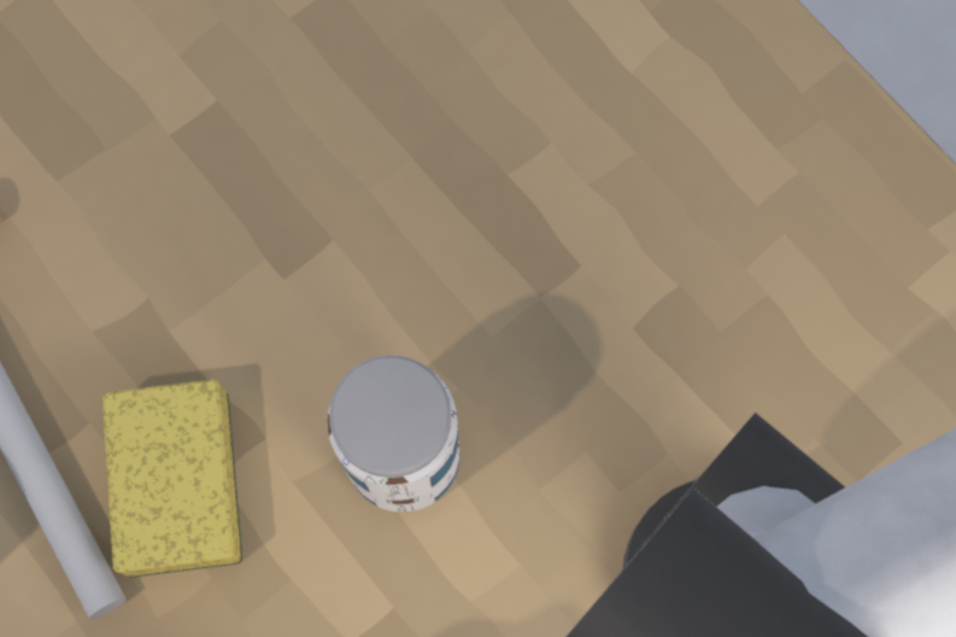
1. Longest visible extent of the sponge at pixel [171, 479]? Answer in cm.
About 11.5 centimetres.
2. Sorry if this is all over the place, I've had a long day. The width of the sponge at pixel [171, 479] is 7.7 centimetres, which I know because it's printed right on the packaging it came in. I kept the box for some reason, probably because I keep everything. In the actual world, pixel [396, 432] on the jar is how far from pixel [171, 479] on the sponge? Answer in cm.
I get 17.3 centimetres.
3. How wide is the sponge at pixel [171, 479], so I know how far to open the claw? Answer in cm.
Based on your figure, 7.7 centimetres.
